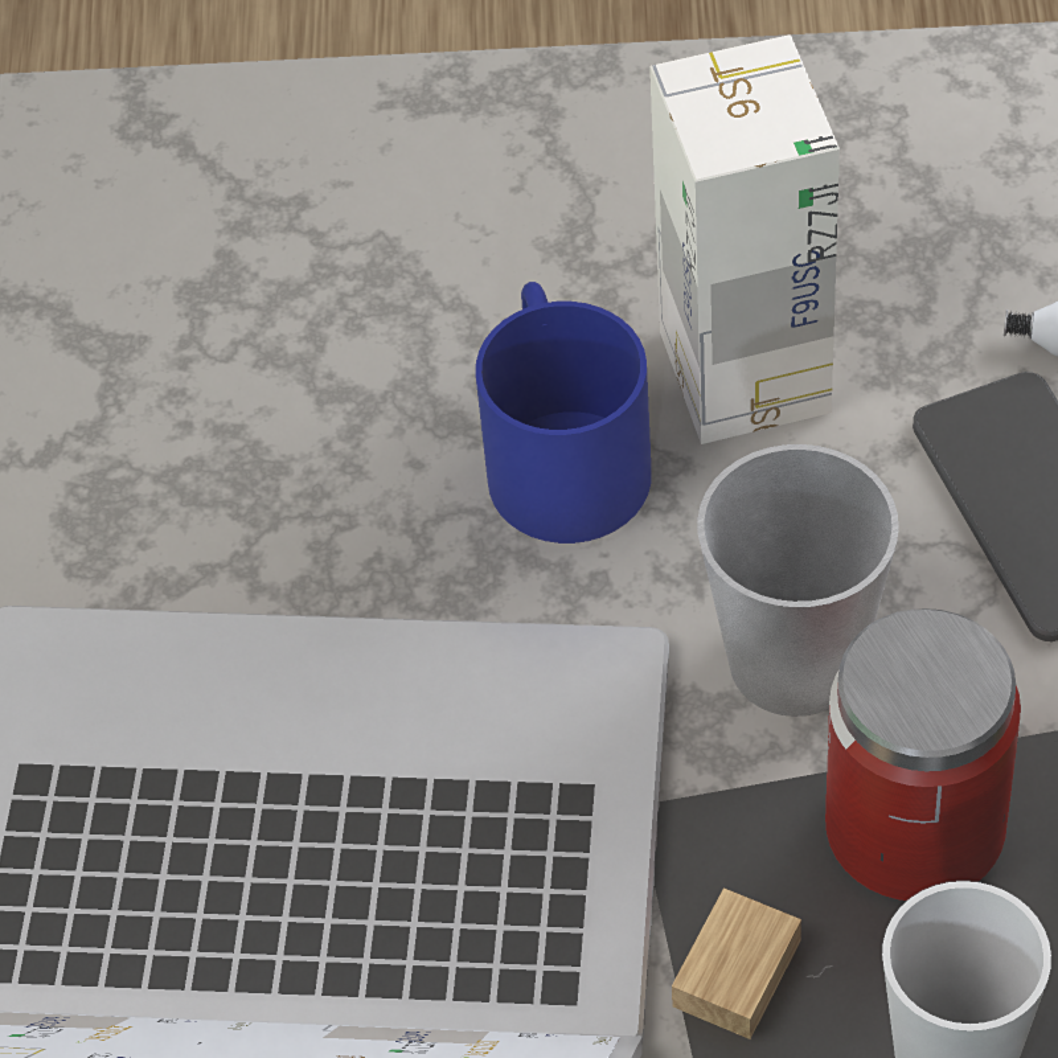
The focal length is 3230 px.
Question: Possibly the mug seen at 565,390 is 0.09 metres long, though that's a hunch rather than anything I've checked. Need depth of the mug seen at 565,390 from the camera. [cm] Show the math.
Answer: True size ≈ 11.5 cm
Opposite edges: (558, 302), (568, 542)
Size in pixels = √((568 - 558)² + (542 - 302)²) = 240 px
Distance from the camera = focal length · true size / size in pixels = 3230 · 11.5 / 240 = 154.8 cm
